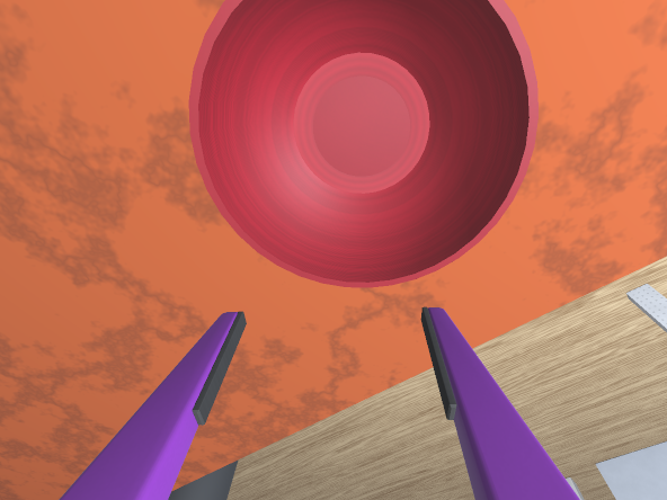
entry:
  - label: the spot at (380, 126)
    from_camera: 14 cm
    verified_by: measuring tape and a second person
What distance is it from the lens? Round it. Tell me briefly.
Depth: 14 cm.
